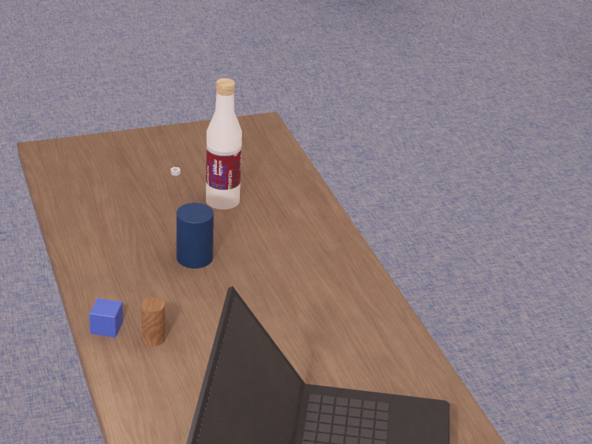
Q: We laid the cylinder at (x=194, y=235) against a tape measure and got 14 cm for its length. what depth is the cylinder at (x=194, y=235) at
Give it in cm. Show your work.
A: True size ≈ 14.0 cm (your figure)
Edge pixels: (195, 202), (195, 268)
Apparent size = 268 - 202 = 66 px
Focal length ≈ 1180 px
Depth = focal length × true size / apparent size = 1180 × 14.0 / 66 = 250.3 cm
